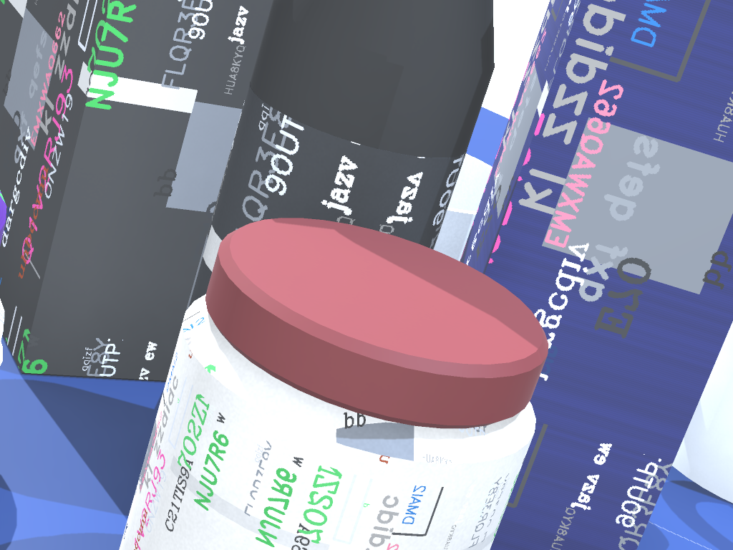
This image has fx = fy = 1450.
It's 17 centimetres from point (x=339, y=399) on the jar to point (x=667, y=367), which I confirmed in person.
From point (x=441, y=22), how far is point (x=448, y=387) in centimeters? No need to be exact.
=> about 13 centimetres
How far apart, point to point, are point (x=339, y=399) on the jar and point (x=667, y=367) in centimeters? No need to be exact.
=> 17 centimetres
